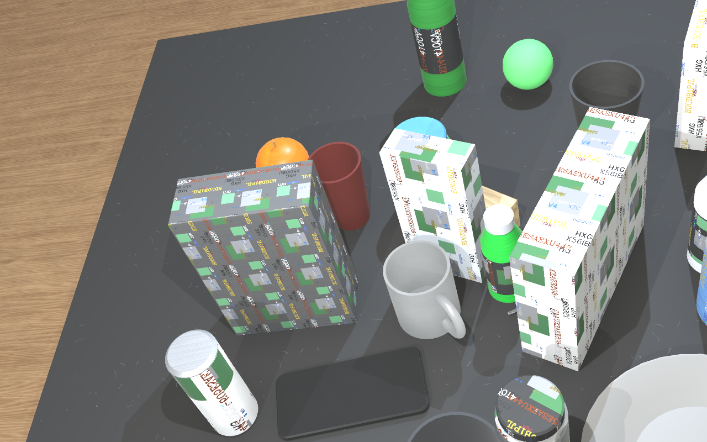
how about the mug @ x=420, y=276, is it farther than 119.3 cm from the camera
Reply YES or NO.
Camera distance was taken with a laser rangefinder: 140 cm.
YES.

